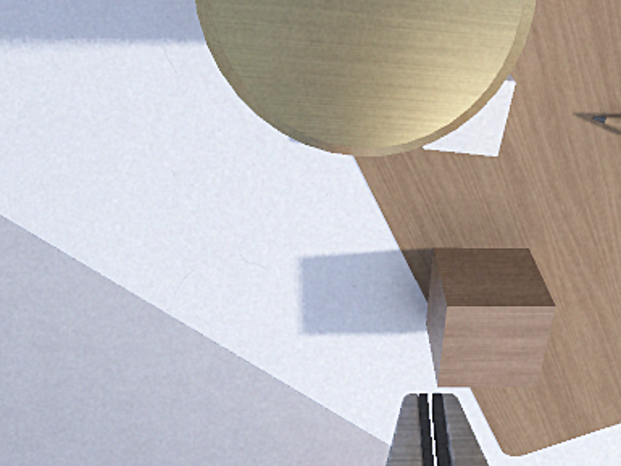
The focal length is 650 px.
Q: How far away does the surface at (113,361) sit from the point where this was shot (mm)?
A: 1519 millimeters
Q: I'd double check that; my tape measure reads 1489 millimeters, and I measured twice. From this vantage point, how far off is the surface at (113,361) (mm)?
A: 1489 millimeters
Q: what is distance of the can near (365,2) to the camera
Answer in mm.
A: 137 millimeters
